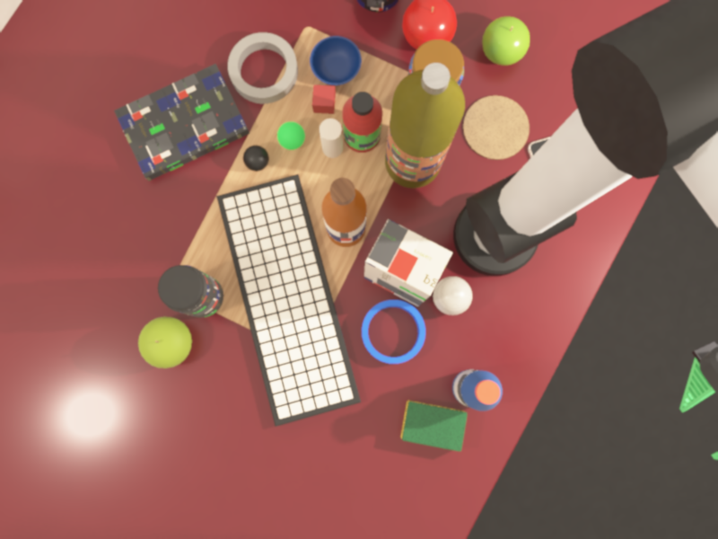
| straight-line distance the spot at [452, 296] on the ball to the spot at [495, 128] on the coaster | 28.5 cm |
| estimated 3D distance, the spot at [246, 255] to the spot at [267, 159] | 15 cm |
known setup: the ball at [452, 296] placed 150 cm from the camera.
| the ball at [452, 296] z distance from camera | 150 cm |
